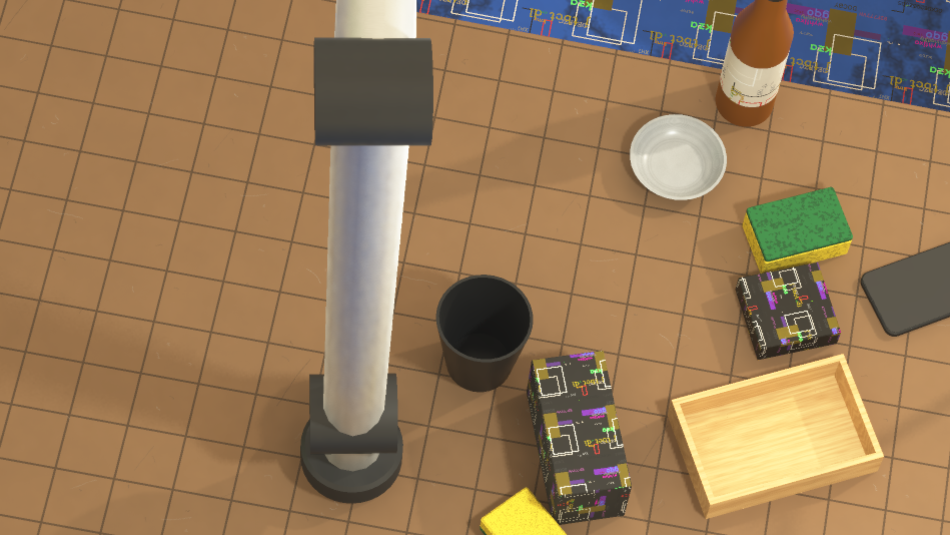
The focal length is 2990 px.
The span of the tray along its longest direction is 19 cm.
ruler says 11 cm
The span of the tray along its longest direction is 11 cm.
